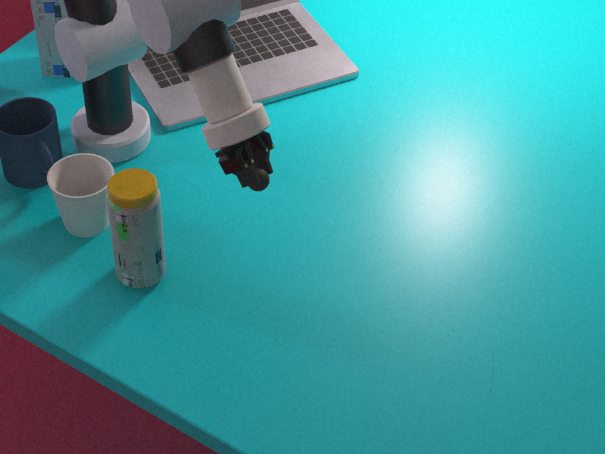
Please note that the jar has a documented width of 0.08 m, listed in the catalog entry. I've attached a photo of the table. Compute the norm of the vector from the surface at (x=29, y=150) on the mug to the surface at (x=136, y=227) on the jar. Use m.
0.32
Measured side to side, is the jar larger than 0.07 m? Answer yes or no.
yes
